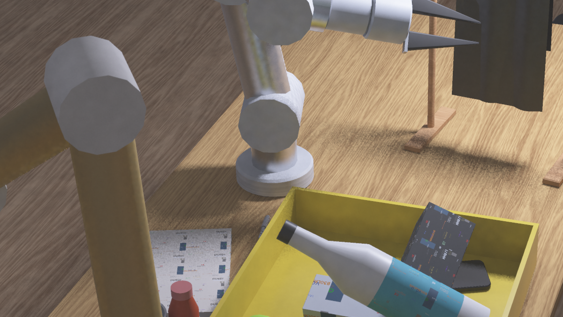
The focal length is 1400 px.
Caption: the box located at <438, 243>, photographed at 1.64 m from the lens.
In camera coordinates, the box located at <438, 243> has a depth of 1.64 m.
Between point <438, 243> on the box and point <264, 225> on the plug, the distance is 0.32 m.
